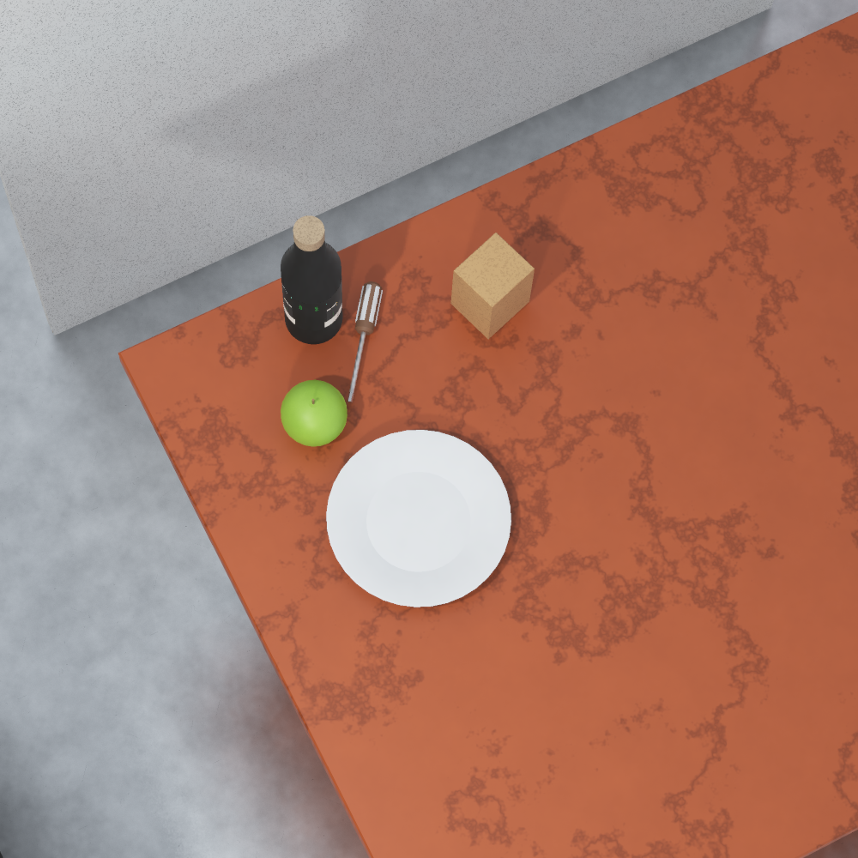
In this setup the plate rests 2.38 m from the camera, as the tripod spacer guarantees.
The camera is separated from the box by 2.37 m.
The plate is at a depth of 2.38 m.
